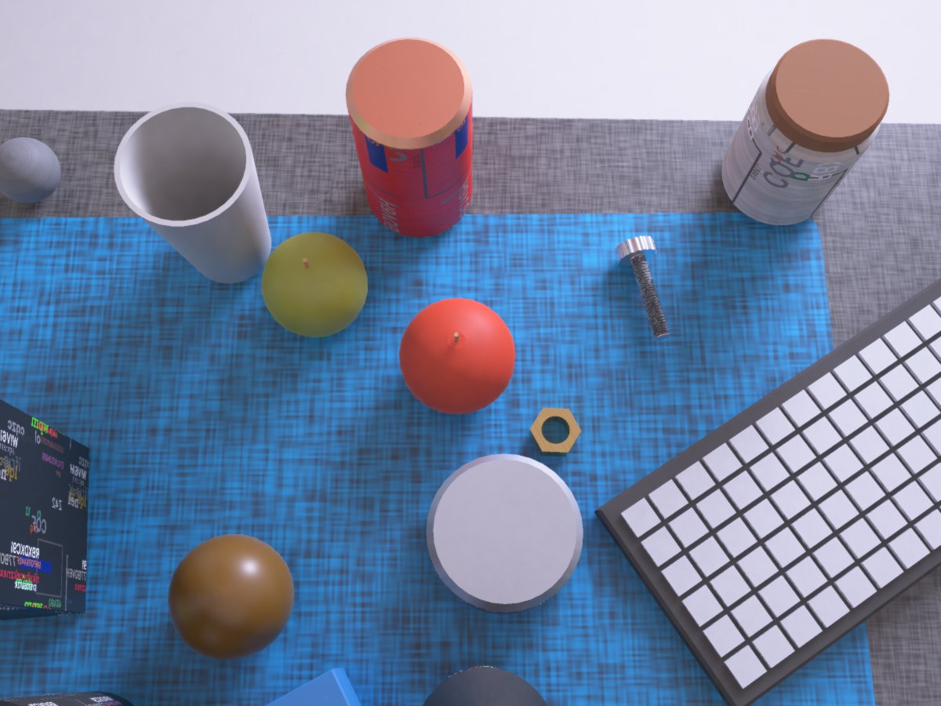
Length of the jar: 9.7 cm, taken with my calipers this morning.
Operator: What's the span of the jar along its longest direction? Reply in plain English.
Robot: The true length of the jar, not its pixel size, is 9.7 cm.
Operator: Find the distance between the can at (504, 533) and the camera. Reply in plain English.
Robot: Relative to the camera, the can at (504, 533) sits at a depth of 45.5 cm.
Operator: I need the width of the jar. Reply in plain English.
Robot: The width across the jar works out to 5.5 cm.
